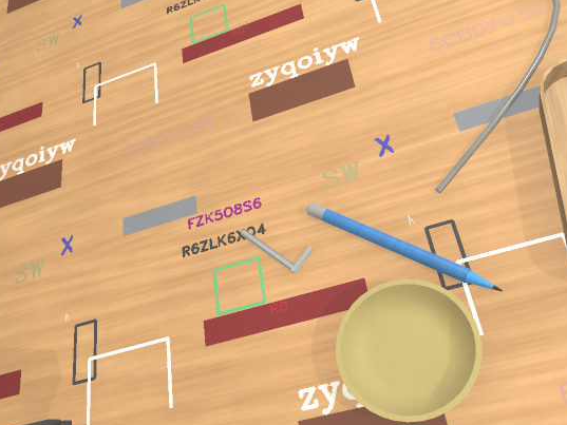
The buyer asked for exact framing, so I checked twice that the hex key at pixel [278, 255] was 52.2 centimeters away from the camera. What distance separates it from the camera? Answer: 52.2 centimeters.
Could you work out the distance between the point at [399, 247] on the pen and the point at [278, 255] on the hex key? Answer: 10.6 centimeters.
